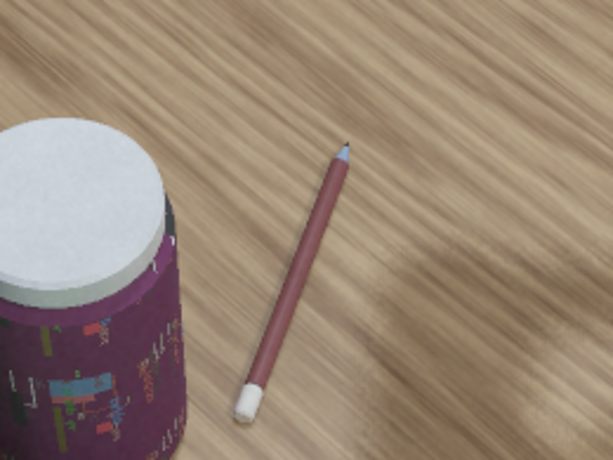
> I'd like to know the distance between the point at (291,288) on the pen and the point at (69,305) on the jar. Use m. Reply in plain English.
It comes to 0.177 metres.
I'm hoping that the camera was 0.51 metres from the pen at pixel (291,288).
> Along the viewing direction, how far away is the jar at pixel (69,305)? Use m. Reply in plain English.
0.782 metres.
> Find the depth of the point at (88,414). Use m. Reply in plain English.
Depth: 0.834 metres.
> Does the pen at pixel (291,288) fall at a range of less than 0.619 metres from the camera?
no
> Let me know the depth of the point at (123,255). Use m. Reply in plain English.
About 0.78 metres from the camera.
